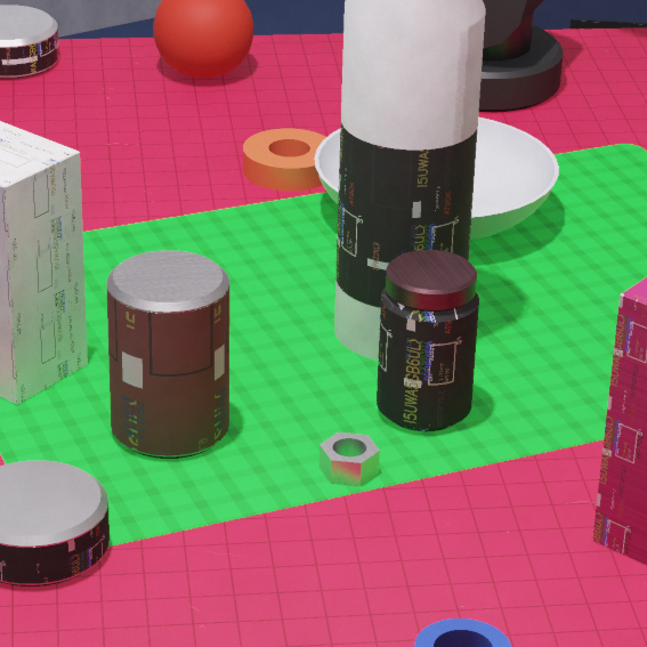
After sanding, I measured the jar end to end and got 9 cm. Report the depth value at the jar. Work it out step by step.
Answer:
True span: about 9.0 cm (from the question)
Opposite edges: (424, 431), (432, 251)
Span in pixels = sqrt((432 - 424)^2 + (431 - 251)^2) = 180 px
Focal length: about 2220 px
Depth = focal length * true span / span in pixels = 2220 * 9.0 / 180 = 111.0 cm
